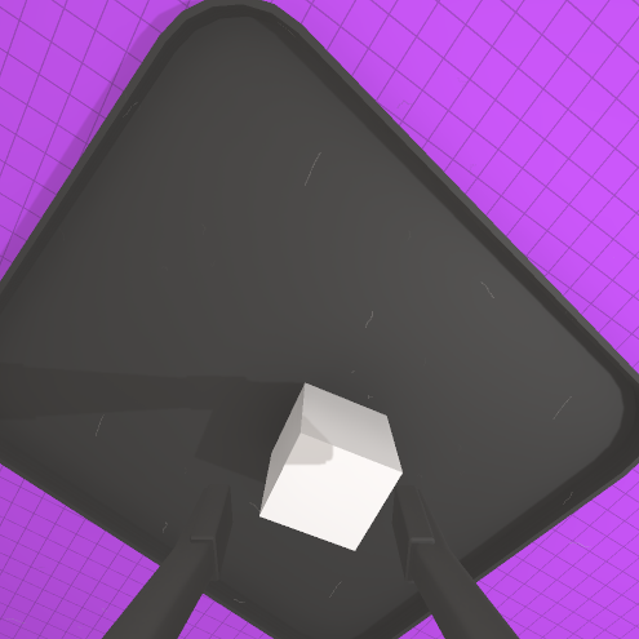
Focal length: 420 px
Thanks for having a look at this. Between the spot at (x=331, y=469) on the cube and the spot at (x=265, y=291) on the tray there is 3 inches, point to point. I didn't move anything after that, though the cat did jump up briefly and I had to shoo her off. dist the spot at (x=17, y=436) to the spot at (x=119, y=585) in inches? About 4.1 inches.
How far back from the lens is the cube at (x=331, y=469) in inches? About 6.1 inches.
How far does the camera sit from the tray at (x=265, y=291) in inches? About 7 inches.
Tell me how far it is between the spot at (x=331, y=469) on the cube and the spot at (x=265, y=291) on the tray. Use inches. 3 inches.
